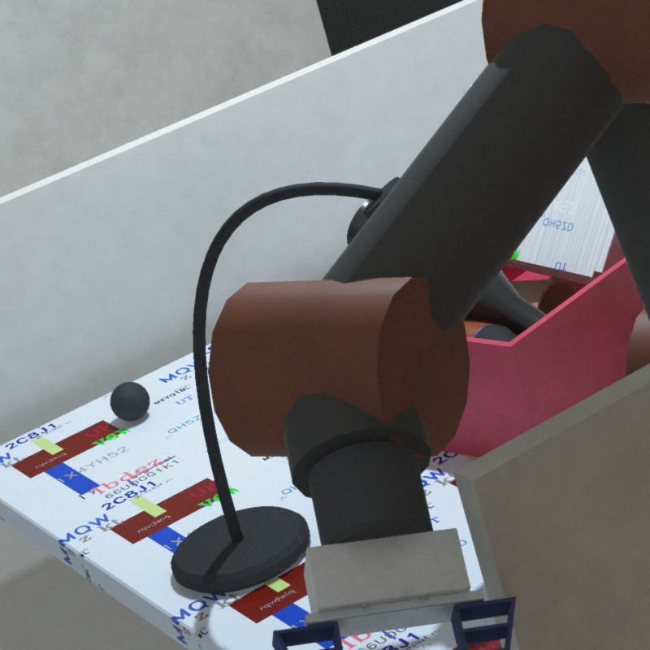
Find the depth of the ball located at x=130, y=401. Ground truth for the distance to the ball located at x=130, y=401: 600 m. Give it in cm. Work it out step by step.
600 m can't be right, so I'll go by the picture.
Real size ≈ 3.9 cm
Endpoints: (116, 415), (143, 387)
Apparent size = √((143 - 116)² + (415 - 387)²) = 39 px
Focal length ≈ 2190 px
Distance = focal length · real size / apparent size = 2190 · 3.9 / 39 = 219.0 cm
